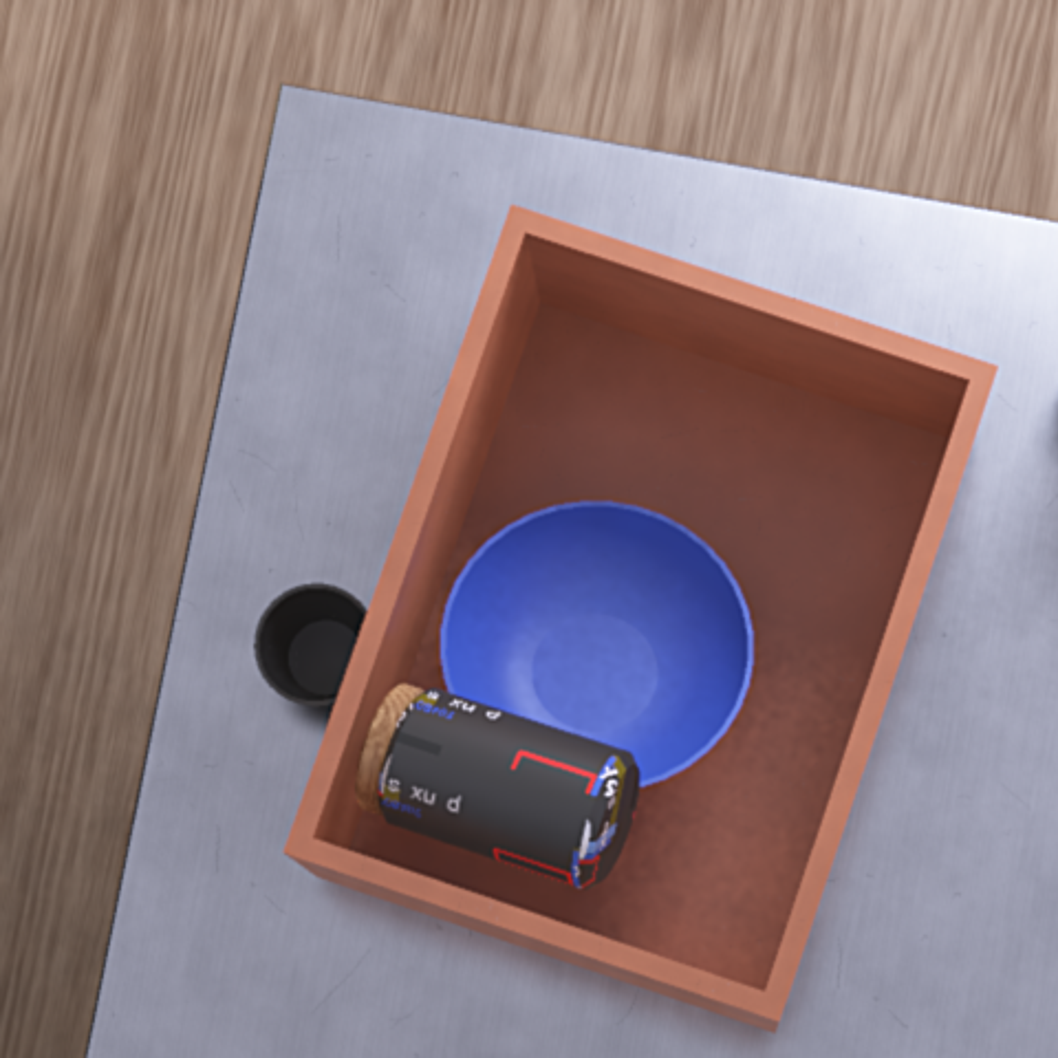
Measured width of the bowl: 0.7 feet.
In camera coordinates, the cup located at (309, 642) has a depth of 10.8 feet.
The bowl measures 0.7 feet across.
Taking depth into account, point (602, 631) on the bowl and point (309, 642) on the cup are 0.7 feet apart.
